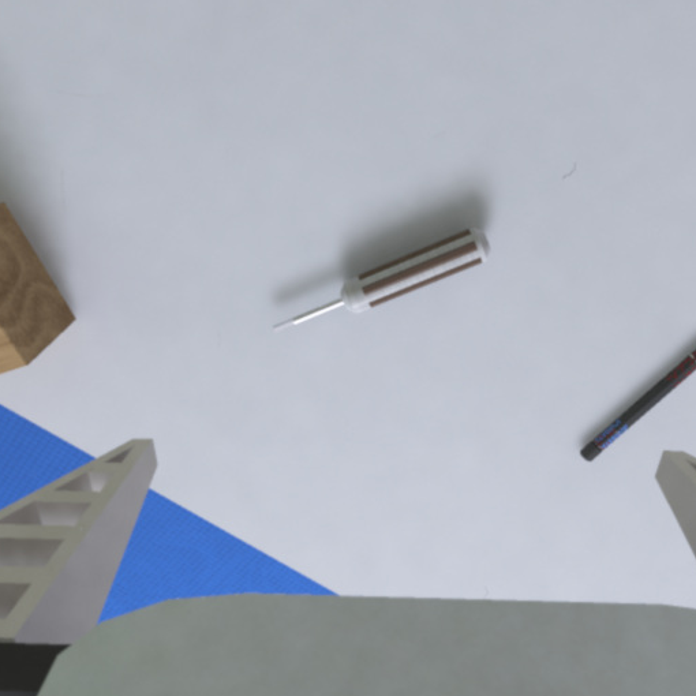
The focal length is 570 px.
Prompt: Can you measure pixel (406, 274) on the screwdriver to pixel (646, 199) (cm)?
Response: 10.2

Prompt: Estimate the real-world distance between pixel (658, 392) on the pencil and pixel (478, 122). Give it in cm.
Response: 15

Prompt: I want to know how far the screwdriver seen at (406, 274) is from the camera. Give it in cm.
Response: 23

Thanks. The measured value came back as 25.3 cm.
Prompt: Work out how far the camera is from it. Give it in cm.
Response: 25.3

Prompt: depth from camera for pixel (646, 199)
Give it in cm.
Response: 25.2

